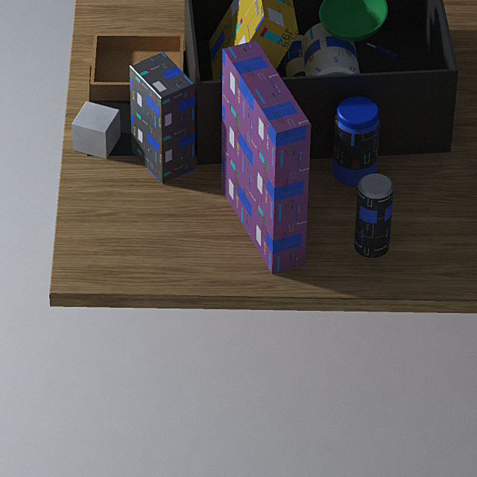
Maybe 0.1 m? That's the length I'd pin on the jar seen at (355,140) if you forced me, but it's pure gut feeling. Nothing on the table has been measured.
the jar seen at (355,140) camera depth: 3.8 m.
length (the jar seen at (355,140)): 0.14 m.
